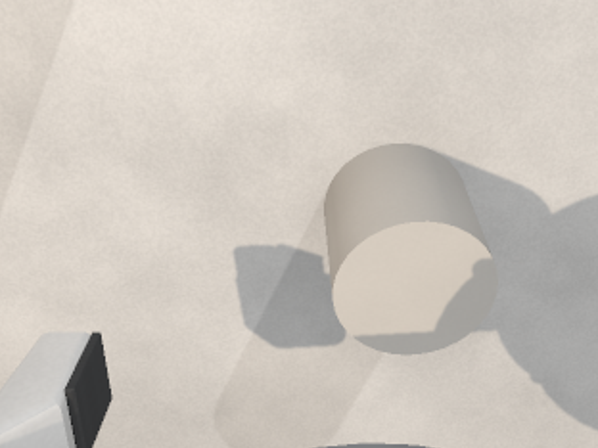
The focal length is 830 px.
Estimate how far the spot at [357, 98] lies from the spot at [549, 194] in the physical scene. 51 mm.
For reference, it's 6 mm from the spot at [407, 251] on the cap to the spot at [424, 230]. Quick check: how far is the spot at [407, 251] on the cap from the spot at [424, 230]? 6 mm.
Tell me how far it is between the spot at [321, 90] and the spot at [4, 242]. 85 mm.
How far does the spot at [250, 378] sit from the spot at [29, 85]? 98 mm.
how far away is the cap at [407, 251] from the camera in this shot 169 mm.
